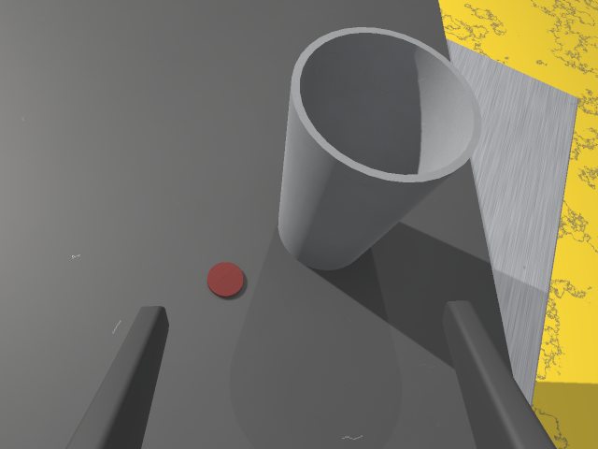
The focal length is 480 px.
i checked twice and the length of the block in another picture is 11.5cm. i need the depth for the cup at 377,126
22.6cm
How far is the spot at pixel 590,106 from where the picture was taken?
138.4cm
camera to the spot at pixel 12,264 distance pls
22.5cm
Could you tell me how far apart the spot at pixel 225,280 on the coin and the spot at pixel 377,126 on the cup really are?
10.4cm
